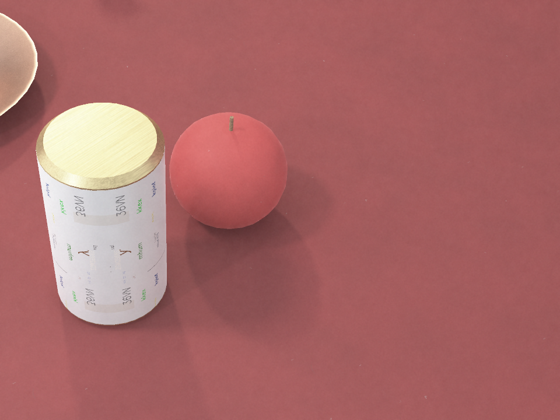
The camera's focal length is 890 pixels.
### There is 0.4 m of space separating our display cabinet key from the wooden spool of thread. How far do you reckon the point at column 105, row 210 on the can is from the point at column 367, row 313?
The direct distance between the point at column 105, row 210 on the can and the point at column 367, row 313 works out to 0.184 m.

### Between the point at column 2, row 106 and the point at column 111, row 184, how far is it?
A straight line from the point at column 111, row 184 to the point at column 2, row 106 would be 0.223 m long.

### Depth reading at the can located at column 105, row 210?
The z-distance from the camera to the can located at column 105, row 210 is 0.453 m.

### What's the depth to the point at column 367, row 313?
Relative to the camera, the point at column 367, row 313 sits at a depth of 0.55 m.

